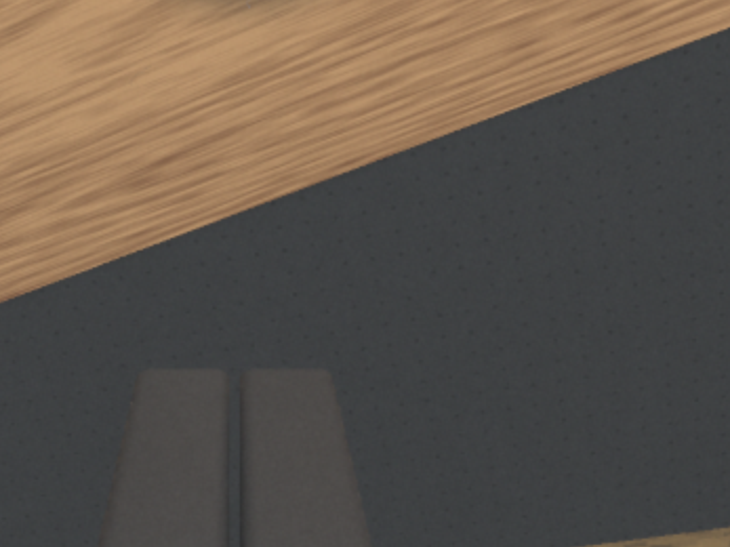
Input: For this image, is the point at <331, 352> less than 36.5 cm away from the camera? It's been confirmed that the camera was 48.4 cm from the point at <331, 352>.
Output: No.
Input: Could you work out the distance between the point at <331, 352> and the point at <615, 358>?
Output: 10.6 cm.
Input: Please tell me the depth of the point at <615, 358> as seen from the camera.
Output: 49.4 cm.
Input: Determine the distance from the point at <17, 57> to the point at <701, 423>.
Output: 29.6 cm.
